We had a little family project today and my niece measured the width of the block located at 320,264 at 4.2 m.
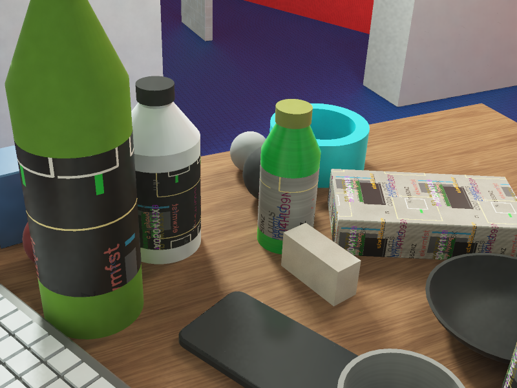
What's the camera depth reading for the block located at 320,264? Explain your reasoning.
4.2 m can't be right, so I'll go by the picture.
Physical size ≈ 4.2 cm
Endpoints: (304, 282), (335, 243)
Size in the image = √((335 − 304)² + (282 − 243)²) = 50 px
Focal length ≈ 660 px
Distance = focal length × physical size ÷ size in the image = 660 × 4.2 ÷ 50 = 55.4 cm
